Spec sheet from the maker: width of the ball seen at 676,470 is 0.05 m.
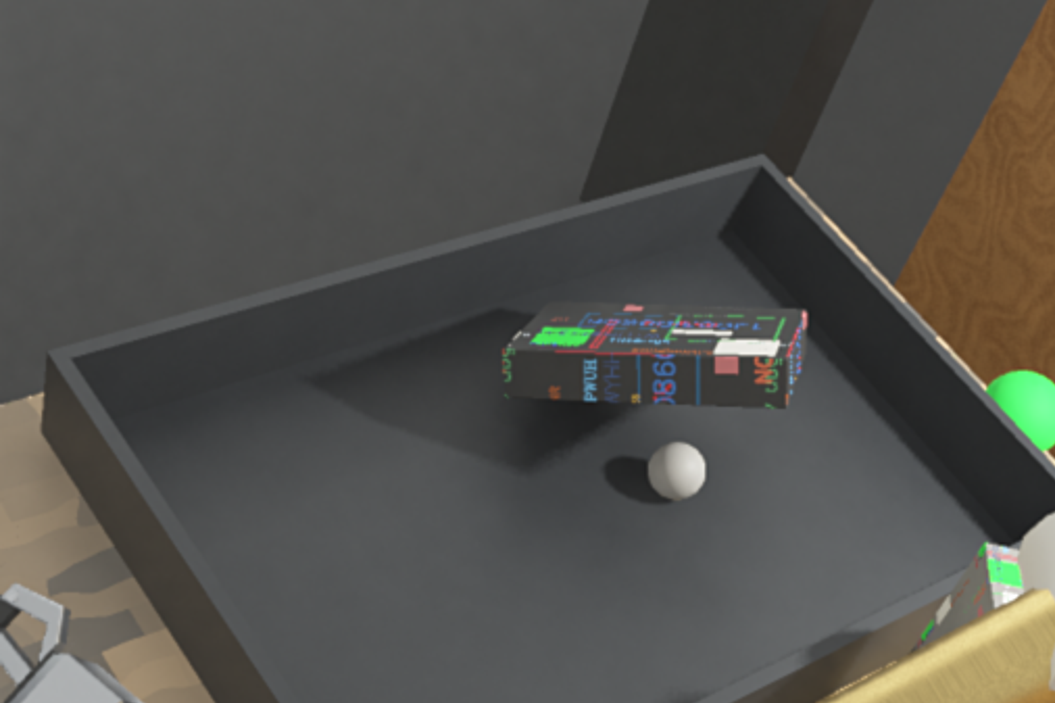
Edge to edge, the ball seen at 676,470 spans 0.05 m.
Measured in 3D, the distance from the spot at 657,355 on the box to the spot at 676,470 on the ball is 0.13 m.
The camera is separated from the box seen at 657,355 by 1.62 m.
